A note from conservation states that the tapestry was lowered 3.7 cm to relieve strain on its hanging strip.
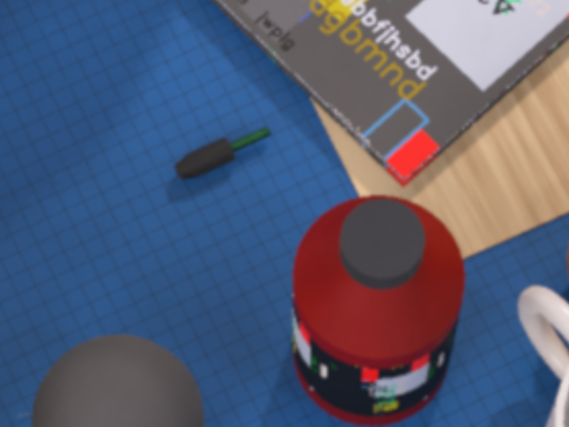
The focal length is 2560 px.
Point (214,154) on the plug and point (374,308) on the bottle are 15.6 cm apart.
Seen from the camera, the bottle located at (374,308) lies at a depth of 92 cm.
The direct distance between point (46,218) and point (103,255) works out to 2.9 cm.
